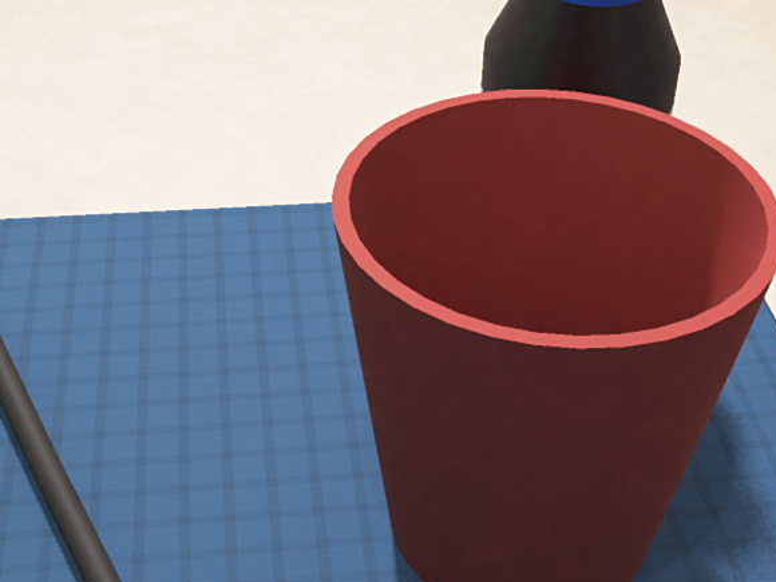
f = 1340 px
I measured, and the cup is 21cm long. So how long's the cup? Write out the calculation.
True span ≈ 21.0 cm (from the question)
There's nothing to calculate: the length is 21.0 cm.
